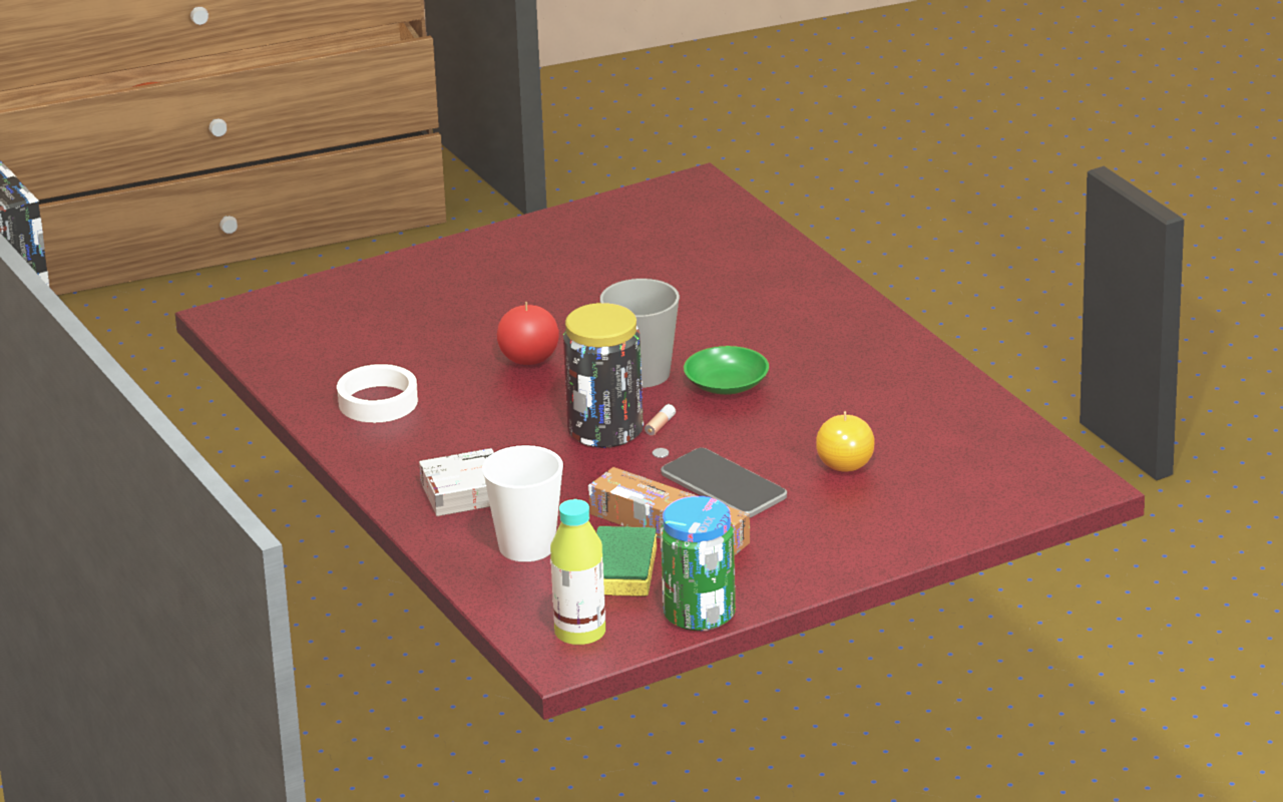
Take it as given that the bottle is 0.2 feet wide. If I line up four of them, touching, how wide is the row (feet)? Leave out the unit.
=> 0.8
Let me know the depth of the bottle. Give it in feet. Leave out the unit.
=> 15
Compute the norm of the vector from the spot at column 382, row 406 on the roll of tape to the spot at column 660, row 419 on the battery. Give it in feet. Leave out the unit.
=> 1.2
